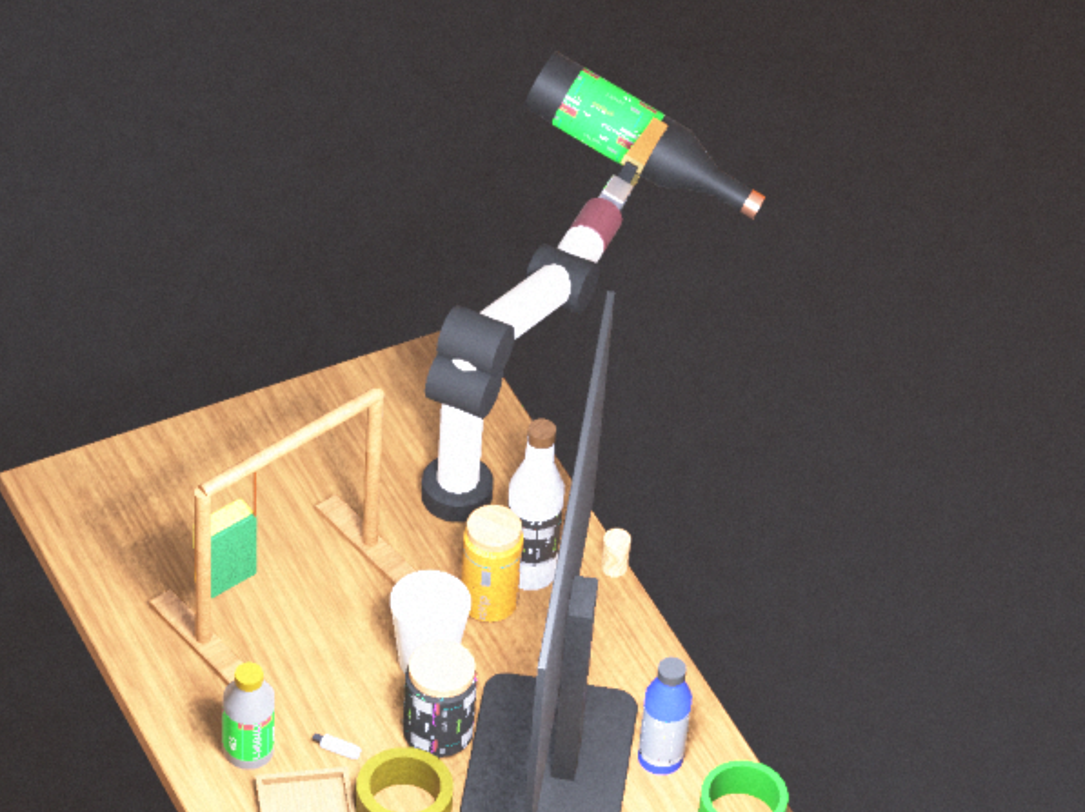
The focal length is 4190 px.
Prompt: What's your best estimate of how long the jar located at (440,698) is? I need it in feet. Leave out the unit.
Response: 0.4

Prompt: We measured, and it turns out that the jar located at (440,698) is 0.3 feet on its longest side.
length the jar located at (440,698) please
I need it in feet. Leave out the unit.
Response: 0.3

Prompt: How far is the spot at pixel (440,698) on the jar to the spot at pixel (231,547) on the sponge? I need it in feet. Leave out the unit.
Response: 0.7

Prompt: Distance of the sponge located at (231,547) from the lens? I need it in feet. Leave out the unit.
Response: 10.7

